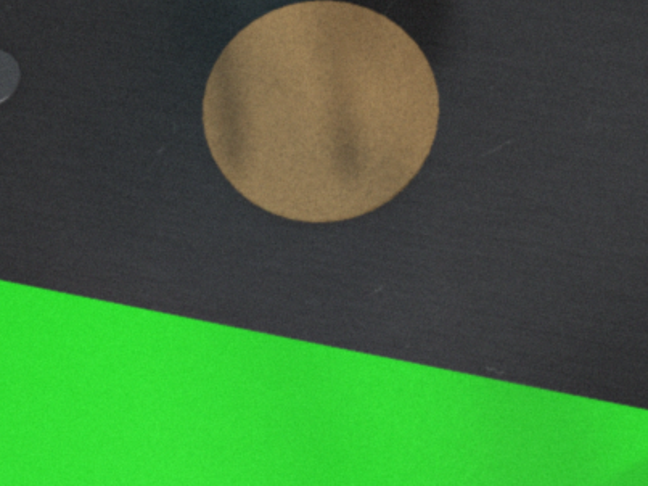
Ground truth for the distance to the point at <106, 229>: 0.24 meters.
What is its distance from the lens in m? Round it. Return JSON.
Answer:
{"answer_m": 0.24}
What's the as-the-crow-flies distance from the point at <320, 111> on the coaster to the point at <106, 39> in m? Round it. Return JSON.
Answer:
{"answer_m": 0.08}
